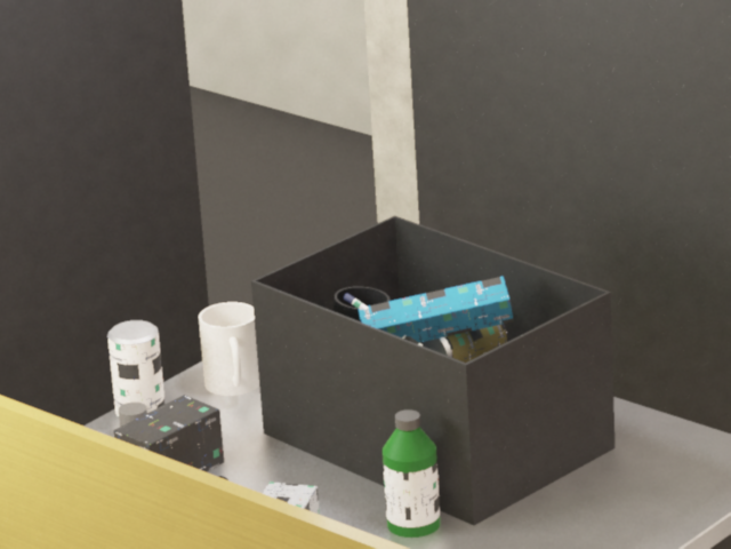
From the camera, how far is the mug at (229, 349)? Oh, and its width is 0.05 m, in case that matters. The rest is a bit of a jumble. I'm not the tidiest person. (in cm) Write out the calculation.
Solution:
Physical size ~ 5.0 cm, as given
Edge pixels: (203, 351), (255, 347)
Size in pixels = sqrt((255 - 203)**2 + (351 - 347)**2) = 52 px
Focal length ~ 3250 px
Distance from the camera = focal length * physical size / size in pixels = 3250 * 5.0 / 52 = 312.5 cm
